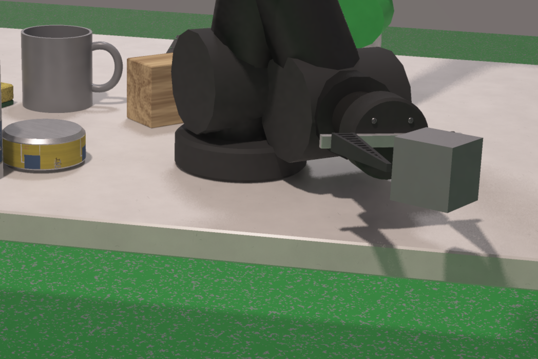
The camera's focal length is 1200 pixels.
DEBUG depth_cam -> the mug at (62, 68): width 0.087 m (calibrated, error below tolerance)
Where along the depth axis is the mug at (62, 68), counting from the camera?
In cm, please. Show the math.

Physical size ≈ 8.7 cm (given)
Endpoints: (21, 69), (122, 67)
Size in the image = √((122 - 21)² + (69 - 67)²) = 101 px
Distance = focal length · physical size / size in the image = 1200 · 8.7 / 101 = 103.4 cm
